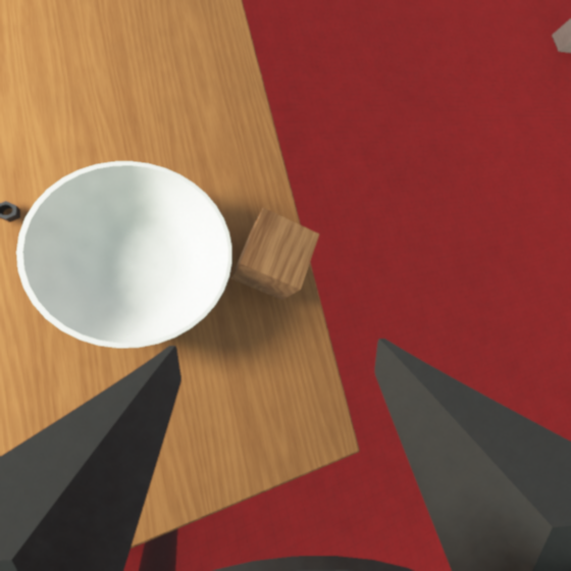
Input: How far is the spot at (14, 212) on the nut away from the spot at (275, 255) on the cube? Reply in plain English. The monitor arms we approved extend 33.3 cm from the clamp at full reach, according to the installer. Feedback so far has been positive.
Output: The 3D distance between the spot at (14, 212) on the nut and the spot at (275, 255) on the cube comes to 20 cm.
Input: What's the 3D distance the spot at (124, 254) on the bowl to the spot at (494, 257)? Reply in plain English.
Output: A string stretched from the spot at (124, 254) on the bowl to the spot at (494, 257) would measure 189.7 cm.
